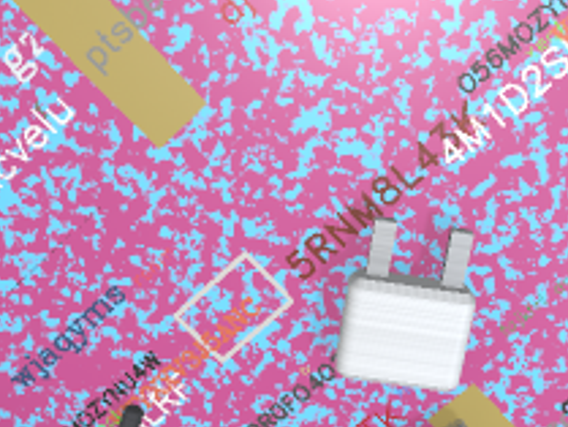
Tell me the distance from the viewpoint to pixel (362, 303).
About 258 mm
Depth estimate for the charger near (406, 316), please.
About 258 mm
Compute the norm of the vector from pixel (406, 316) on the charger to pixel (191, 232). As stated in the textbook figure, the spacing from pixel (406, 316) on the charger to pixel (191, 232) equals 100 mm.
100 mm
